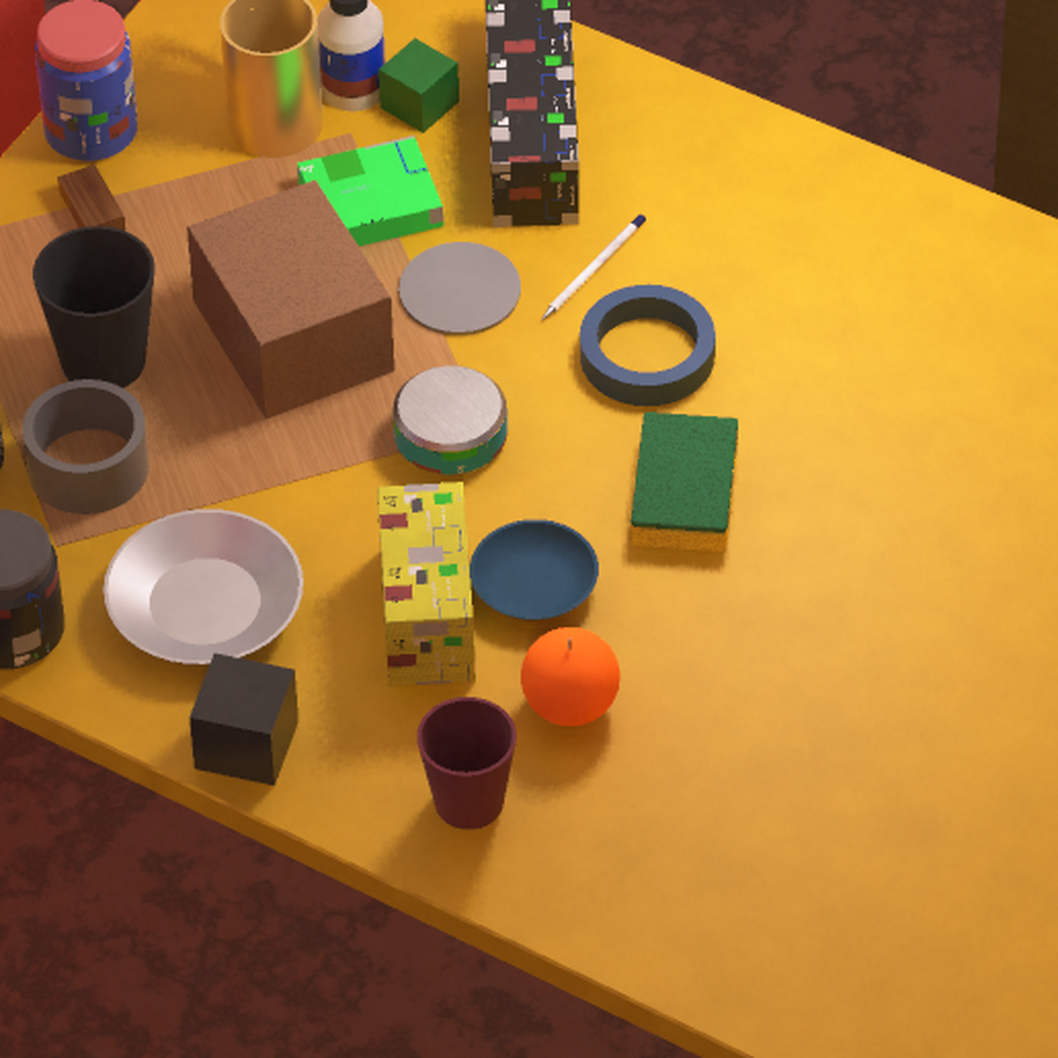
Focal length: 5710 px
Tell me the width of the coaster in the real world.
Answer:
0.09 m.
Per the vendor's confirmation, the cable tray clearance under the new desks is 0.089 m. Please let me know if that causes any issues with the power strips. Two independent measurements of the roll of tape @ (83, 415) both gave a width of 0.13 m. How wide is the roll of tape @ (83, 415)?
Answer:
0.13 m.
